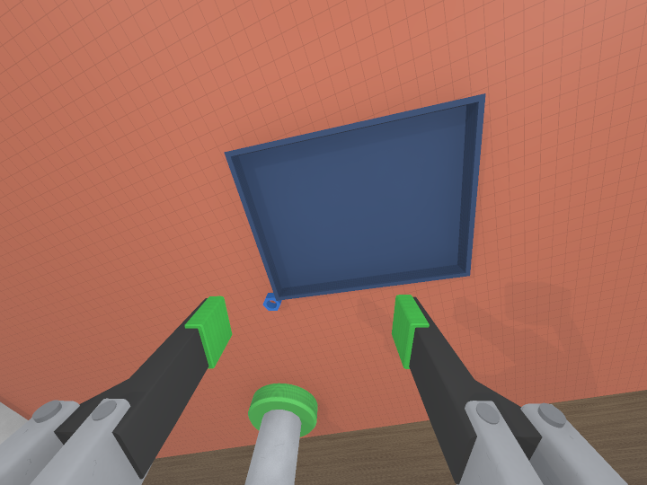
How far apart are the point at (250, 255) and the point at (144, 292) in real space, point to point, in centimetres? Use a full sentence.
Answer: From the point at (250, 255) to the point at (144, 292) it is 12.9 cm.
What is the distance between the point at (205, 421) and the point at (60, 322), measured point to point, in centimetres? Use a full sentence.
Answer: The Euclidean distance from the point at (205, 421) to the point at (60, 322) measures 23 cm.
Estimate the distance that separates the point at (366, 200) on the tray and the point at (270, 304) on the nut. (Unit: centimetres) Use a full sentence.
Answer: The 3D distance between the point at (366, 200) on the tray and the point at (270, 304) on the nut comes to 14 cm.
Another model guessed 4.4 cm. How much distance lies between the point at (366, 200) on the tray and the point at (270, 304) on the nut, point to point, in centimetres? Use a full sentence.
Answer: The vector from the point at (366, 200) on the tray to the point at (270, 304) on the nut has a length of 14 cm.
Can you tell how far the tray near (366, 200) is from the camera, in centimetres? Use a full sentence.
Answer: The camera sees the tray near (366, 200) at a depth of 17.6 cm.
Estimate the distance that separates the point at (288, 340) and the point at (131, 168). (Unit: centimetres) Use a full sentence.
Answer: The 3D distance between the point at (288, 340) and the point at (131, 168) comes to 22 cm.
